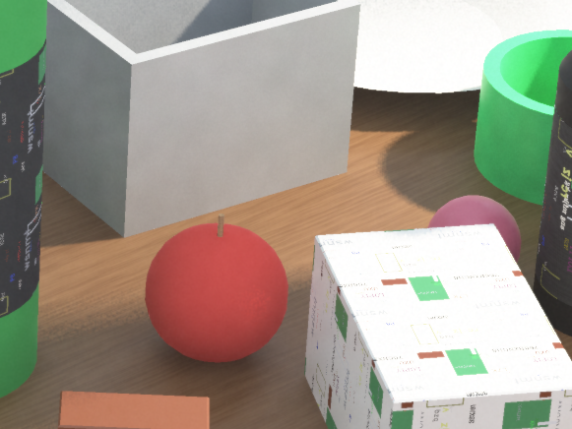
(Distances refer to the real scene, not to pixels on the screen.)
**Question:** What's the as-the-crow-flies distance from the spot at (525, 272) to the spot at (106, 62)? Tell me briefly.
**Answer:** Just about 21 cm.

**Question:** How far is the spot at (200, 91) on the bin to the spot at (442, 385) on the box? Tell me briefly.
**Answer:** About 26 cm.

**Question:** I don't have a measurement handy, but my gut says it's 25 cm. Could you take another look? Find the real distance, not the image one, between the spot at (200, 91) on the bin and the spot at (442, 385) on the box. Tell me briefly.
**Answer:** Looks like 26 cm.

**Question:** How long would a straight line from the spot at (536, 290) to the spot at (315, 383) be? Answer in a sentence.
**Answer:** It comes to 13 cm.

